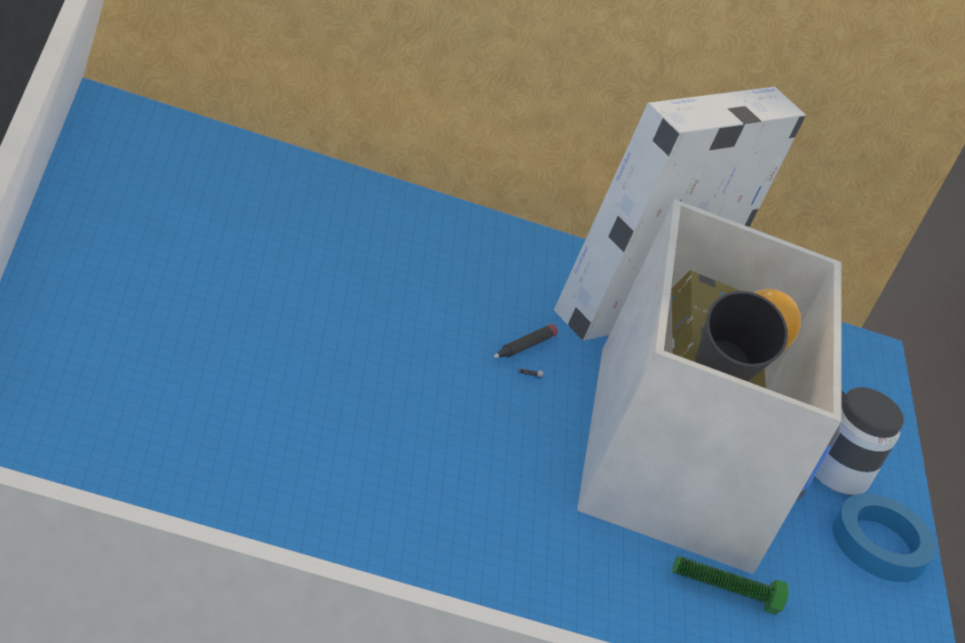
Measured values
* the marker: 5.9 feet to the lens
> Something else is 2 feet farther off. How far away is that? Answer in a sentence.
It works out to 7.9 feet.
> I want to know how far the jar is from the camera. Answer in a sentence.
The distance between the lens and the jar is 5.8 feet.
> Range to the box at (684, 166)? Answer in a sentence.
The distance between the lens and the box at (684, 166) is 5.8 feet.
